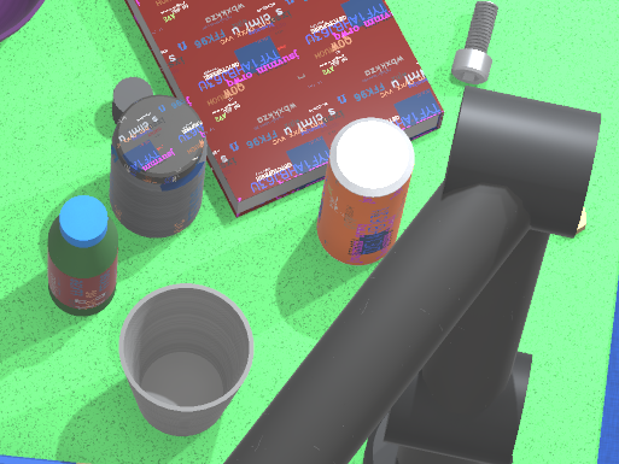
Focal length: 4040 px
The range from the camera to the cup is 2.61 meters.
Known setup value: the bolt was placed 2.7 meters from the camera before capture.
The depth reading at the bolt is 2.7 meters.
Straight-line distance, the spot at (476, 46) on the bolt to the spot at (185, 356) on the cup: 0.29 meters.
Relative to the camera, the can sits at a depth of 2.55 meters.
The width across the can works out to 0.05 meters.
